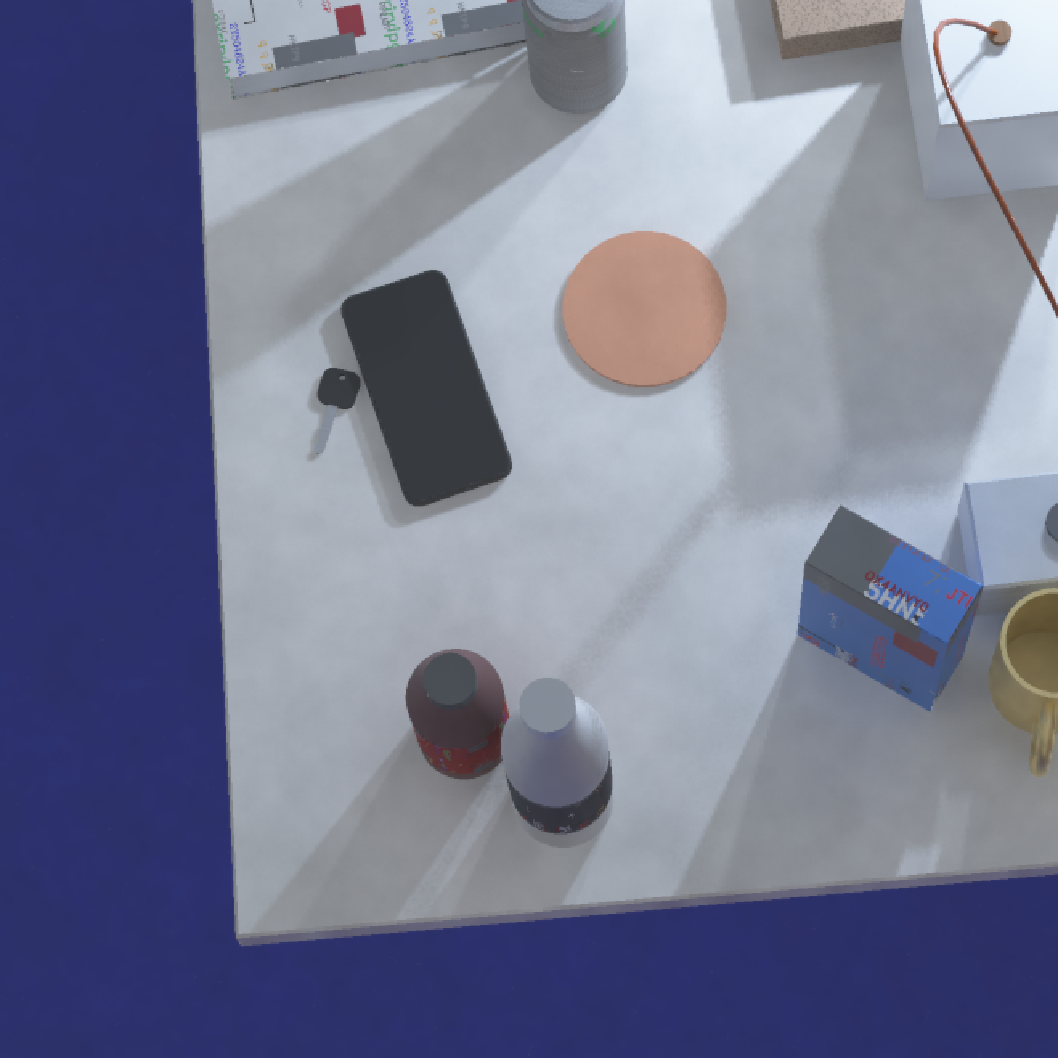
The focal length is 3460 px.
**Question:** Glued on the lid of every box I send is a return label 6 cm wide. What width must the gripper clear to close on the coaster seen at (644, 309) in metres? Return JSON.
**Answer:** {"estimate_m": 0.1}

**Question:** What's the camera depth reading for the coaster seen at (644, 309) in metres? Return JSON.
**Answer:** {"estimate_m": 2.14}

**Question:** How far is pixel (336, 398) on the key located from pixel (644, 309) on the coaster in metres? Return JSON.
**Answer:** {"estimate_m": 0.2}

